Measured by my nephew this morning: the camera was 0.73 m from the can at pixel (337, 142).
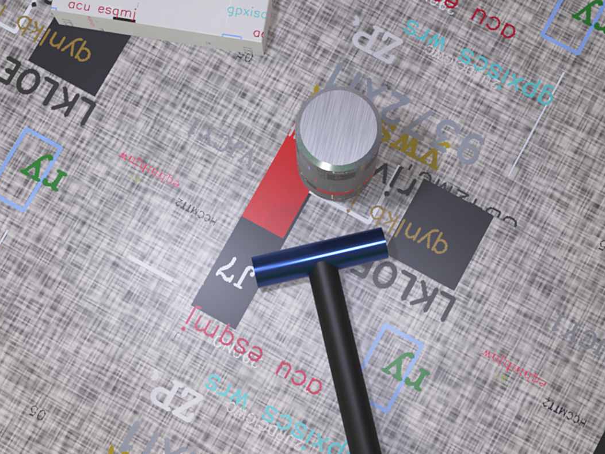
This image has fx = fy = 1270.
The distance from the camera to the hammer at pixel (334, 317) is 0.787 m.
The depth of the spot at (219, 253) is 0.815 m.
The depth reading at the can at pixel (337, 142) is 0.73 m.
